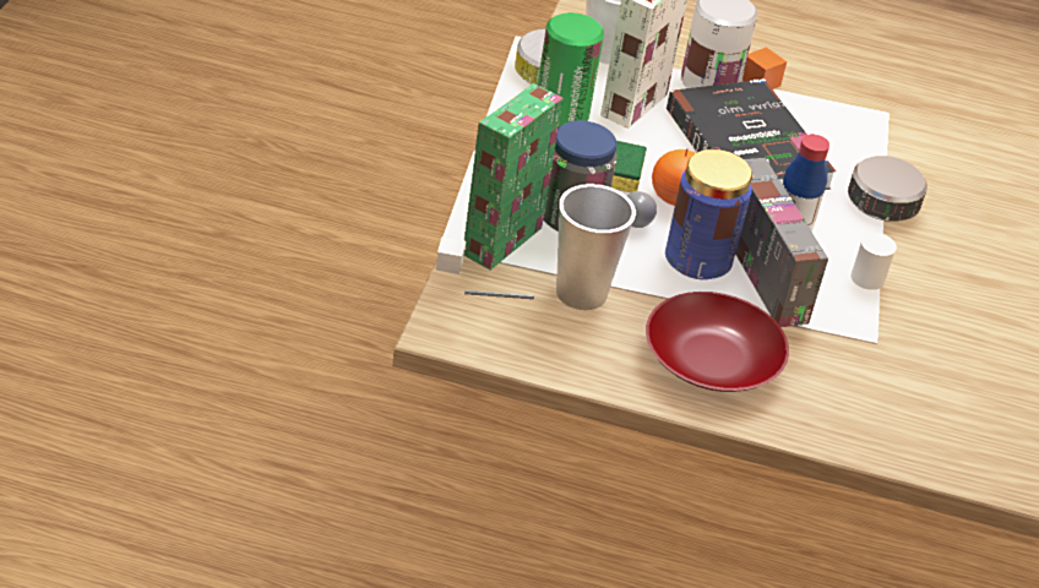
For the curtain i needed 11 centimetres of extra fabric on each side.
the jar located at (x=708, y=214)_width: 7 centimetres
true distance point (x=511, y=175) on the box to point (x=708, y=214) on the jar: 21 centimetres
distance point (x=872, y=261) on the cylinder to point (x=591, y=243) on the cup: 33 centimetres
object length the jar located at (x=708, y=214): 14 centimetres
